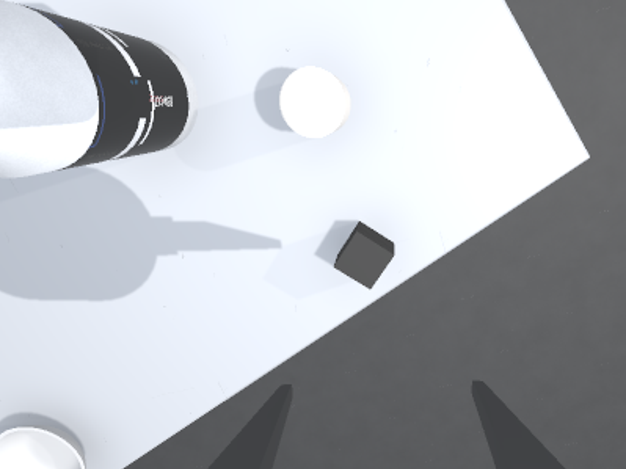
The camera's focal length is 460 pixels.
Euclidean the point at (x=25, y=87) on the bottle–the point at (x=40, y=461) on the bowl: 0.364 m.
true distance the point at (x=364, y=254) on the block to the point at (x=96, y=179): 0.19 m.
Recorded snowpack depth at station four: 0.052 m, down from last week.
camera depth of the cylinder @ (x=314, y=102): 0.264 m.
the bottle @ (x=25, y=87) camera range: 0.185 m.
